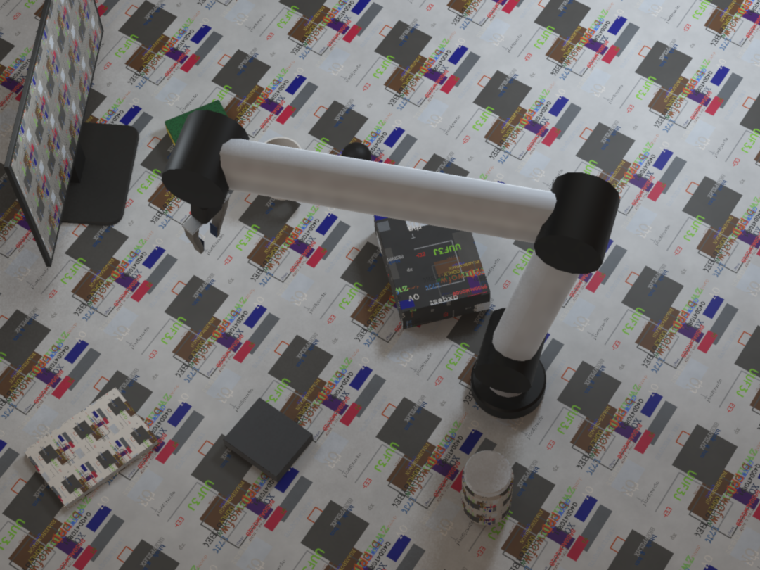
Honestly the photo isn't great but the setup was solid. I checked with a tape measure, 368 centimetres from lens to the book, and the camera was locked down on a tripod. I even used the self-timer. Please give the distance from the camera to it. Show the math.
Depth ~ 368.0 cm (from the question)
Answer: 368.0 cm
